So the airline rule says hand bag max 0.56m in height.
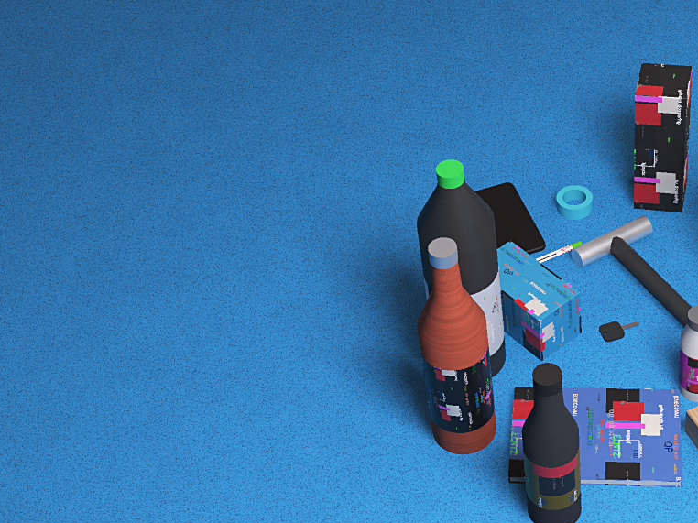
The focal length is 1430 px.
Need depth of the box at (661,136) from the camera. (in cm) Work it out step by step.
Physical span ≈ 6.7 cm
Edge pixels: (635, 136), (688, 138)
Apparent span = √((688 - 635)² + (138 - 136)²) = 53 px
Depth = focal length × physical span / apparent span = 1430 × 6.7 / 53 = 180.8 cm
